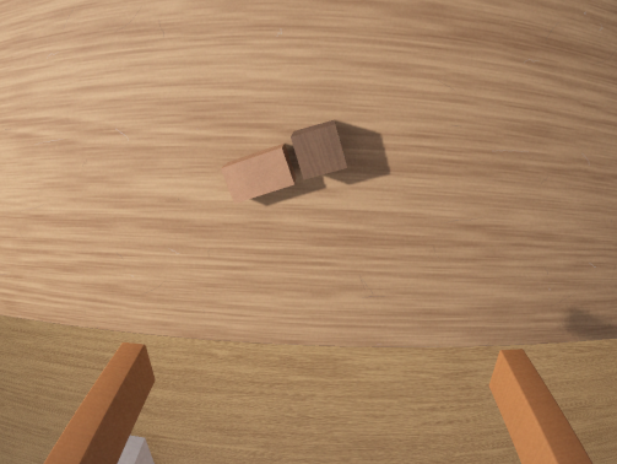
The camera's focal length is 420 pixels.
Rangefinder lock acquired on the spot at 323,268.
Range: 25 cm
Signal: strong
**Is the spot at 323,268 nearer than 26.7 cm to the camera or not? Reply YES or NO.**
YES

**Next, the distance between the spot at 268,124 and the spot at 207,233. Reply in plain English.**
Straight line: 7.4 cm.

